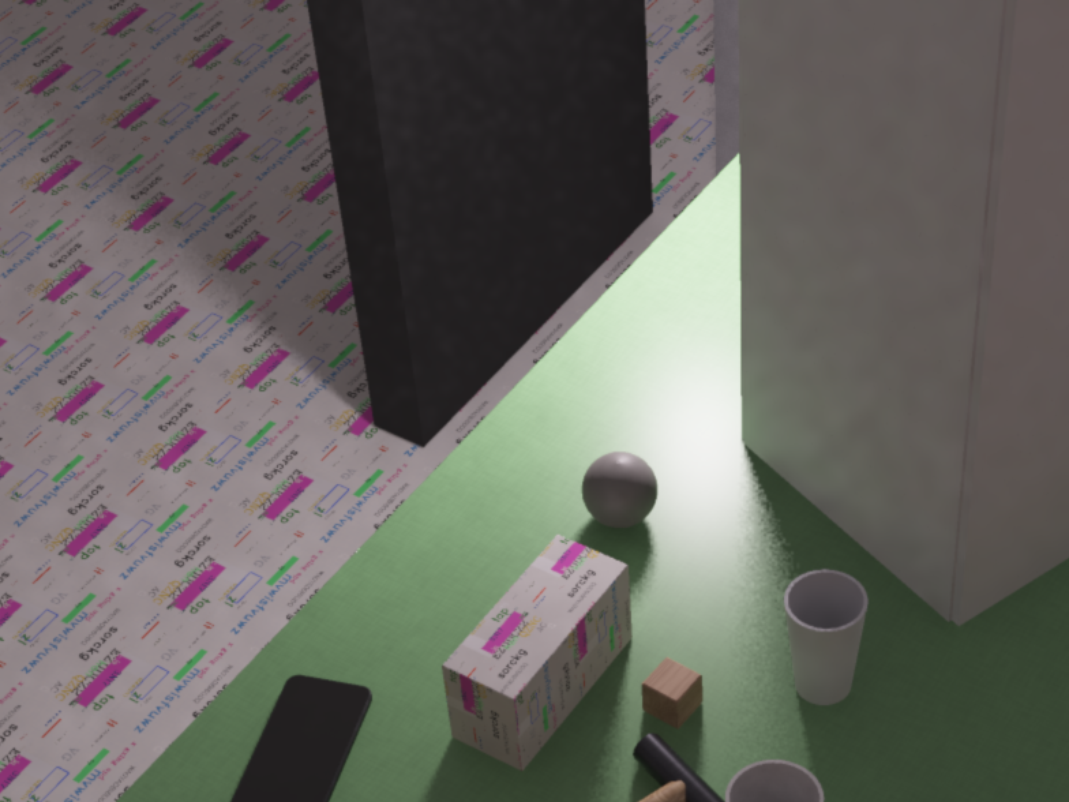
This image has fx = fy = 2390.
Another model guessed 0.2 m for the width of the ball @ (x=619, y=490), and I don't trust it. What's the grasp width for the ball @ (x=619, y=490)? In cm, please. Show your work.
Distance ≈ 205.6 cm
Opposite edges: (581, 489), (657, 489)
Apparent span = 657 − 581 = 76 px
True span = distance × apparent span ÷ focal length = 205.6 × 76 ÷ 2390 = 6.5 cm
